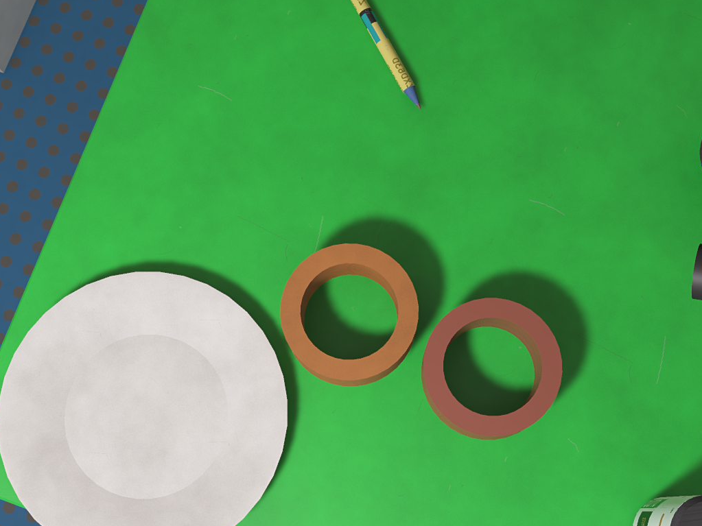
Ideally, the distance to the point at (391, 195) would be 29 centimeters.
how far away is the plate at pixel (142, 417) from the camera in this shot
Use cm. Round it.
98
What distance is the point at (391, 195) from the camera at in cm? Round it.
102
